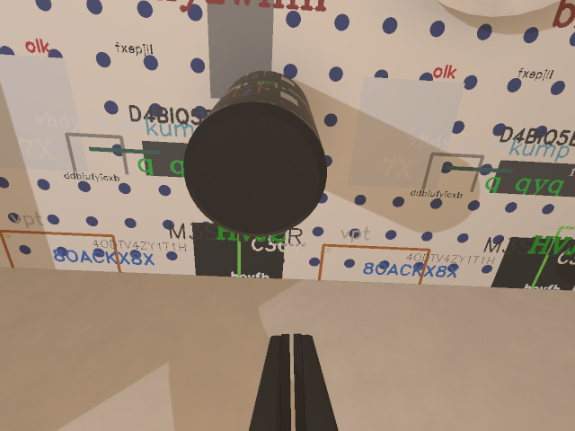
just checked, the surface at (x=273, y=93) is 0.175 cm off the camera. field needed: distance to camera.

I think there's been a mix-up: it looks like 0.175 metres, not 0.175 cm.

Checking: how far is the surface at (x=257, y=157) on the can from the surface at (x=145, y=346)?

0.449 metres.

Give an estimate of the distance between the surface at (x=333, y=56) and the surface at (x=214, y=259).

0.197 metres.

